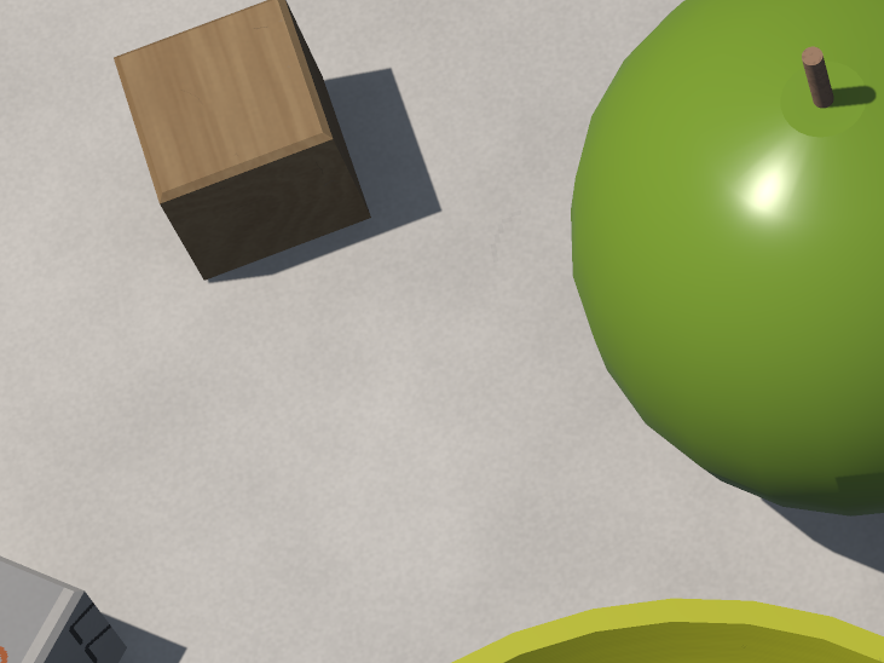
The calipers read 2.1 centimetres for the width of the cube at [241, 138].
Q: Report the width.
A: 2.1 centimetres.
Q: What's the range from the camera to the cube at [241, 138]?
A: 44.6 centimetres.
